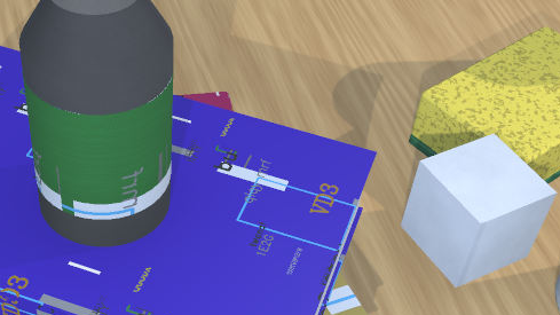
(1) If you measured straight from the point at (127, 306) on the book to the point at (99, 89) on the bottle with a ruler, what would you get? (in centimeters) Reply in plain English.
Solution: Straight-line distance, the point at (127, 306) on the book to the point at (99, 89) on the bottle: 8 cm.
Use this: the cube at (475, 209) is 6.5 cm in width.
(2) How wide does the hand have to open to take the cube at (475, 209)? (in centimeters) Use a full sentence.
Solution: The width of the cube at (475, 209) is 6.5 cm.
